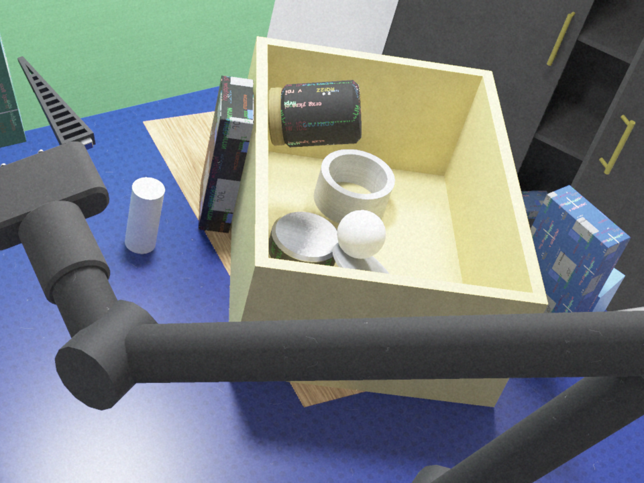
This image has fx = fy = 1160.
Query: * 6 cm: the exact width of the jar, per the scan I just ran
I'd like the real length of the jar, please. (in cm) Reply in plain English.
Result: 9 cm.
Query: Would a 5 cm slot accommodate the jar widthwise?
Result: nope
